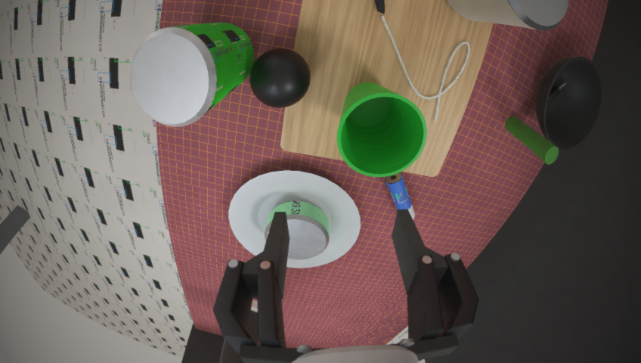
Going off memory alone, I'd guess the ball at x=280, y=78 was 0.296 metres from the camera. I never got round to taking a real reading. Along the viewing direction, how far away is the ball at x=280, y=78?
0.203 metres
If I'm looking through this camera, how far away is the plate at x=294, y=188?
0.325 metres
